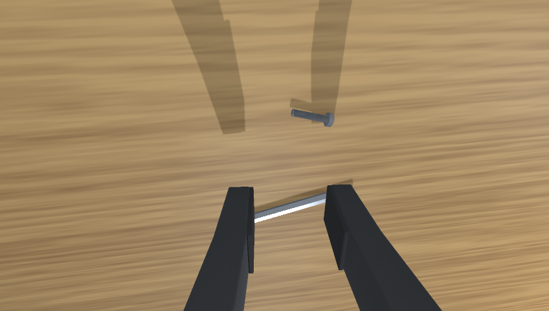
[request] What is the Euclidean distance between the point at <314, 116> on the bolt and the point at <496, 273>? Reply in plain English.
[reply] Estimated: 22.1 cm.
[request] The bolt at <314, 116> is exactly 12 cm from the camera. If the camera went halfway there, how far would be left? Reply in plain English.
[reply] That comes to 6 cm.
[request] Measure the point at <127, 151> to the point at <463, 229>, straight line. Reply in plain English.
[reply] It comes to 21.3 cm.
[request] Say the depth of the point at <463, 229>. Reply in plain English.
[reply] The camera is 19.3 cm from the point at <463, 229>.
